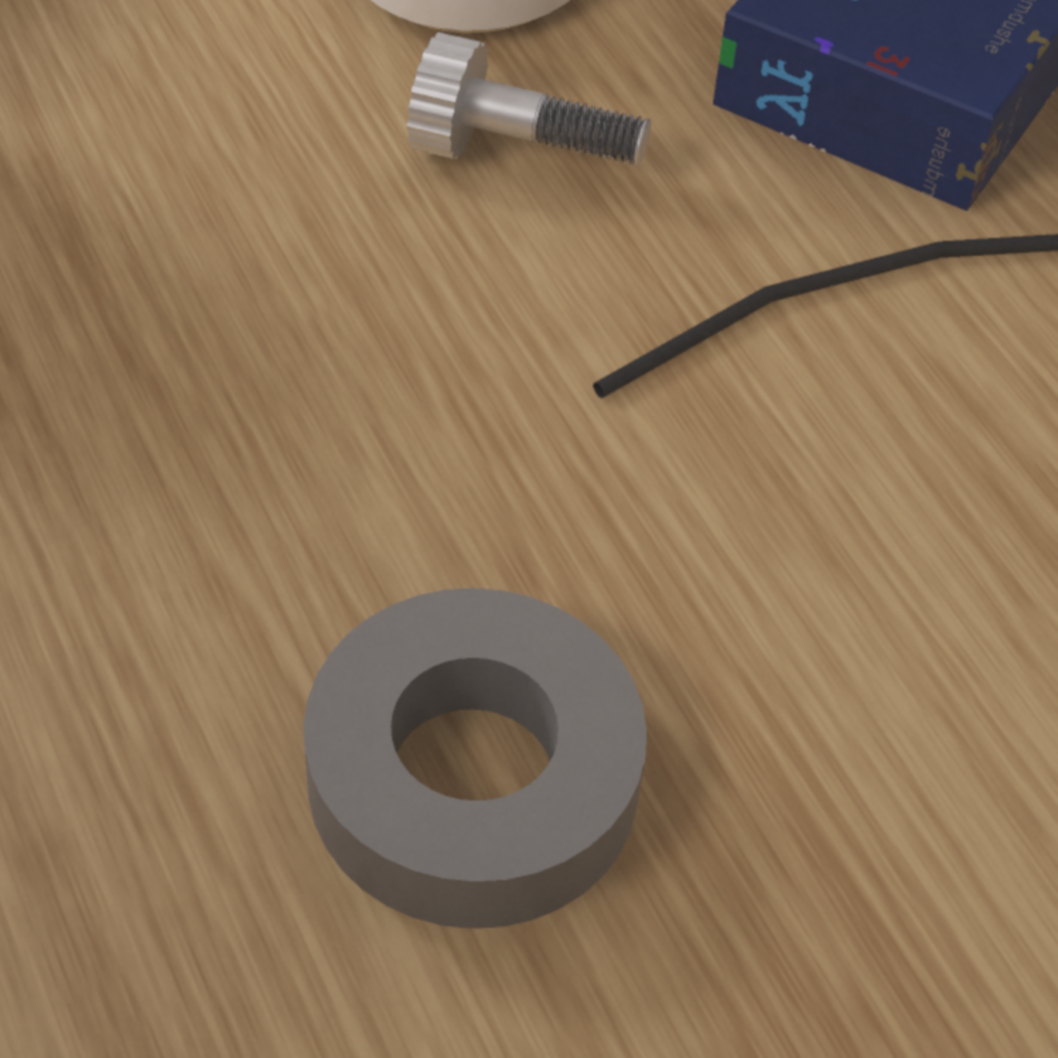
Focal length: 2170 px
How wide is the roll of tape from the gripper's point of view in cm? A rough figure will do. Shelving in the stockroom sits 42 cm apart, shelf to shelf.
~6 cm
